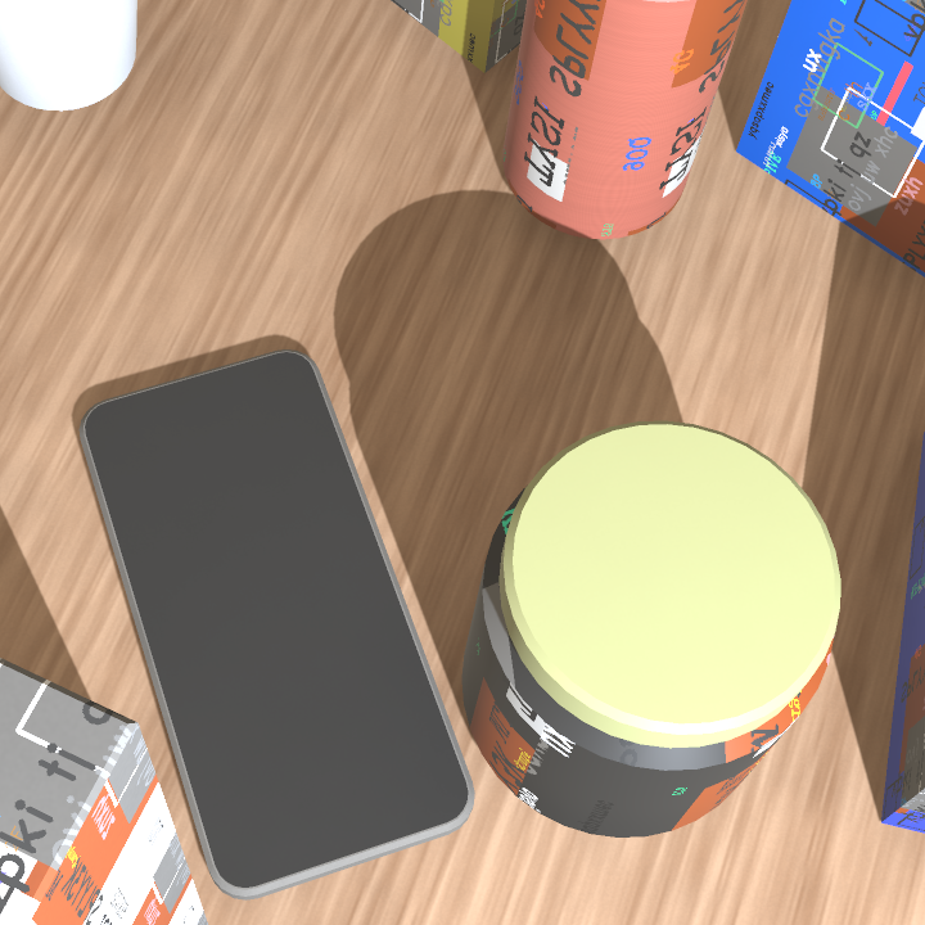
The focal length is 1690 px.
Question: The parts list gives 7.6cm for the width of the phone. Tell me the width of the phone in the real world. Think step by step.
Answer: Actual span ≈ 7.6 cm (given)
So the width is 7.6 cm.
